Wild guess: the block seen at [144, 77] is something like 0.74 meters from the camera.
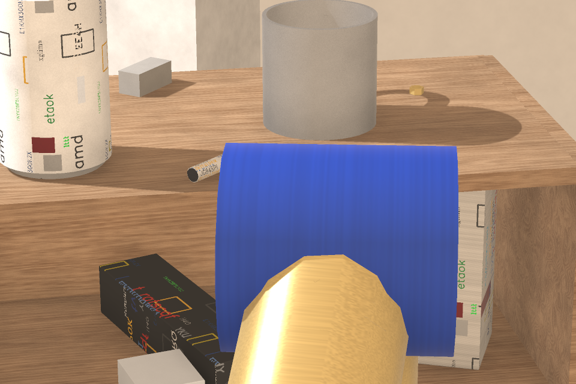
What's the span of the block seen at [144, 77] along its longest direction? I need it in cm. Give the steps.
Distance ≈ 140.5 cm
Edges: (118, 88), (171, 65)
Span in the image = sqrt((171 - 118)^2 + (88 - 65)^2) = 58 px
Focal length ≈ 1830 px
Physical span = distance * span in the image / focal length = 140.5 * 58 / 1830 = 4.5 cm
